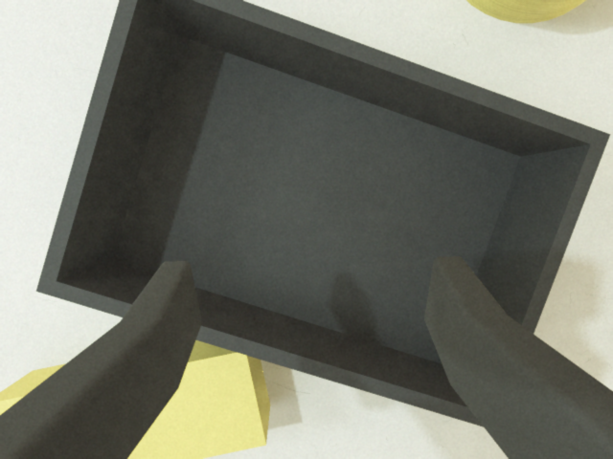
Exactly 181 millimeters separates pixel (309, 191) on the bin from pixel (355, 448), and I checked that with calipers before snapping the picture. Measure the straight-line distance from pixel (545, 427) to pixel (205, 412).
Roughly 186 millimeters.

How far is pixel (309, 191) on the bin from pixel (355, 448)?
181 millimeters.

